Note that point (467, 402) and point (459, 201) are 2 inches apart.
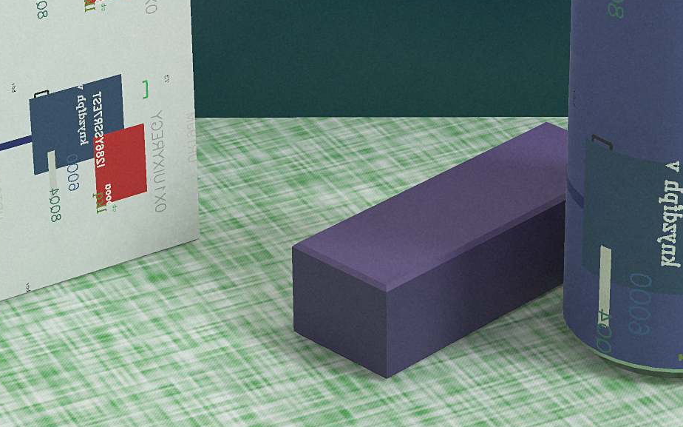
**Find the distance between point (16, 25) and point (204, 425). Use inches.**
Approximately 3.7 inches

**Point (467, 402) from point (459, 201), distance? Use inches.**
2 inches

